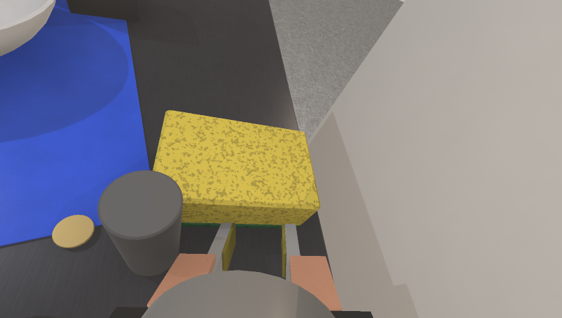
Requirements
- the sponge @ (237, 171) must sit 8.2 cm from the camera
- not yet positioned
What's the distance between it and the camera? 14.5 cm.
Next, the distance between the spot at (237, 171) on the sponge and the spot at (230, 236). 3.7 cm.
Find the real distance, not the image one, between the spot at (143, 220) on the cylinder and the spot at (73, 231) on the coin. 7.8 cm.
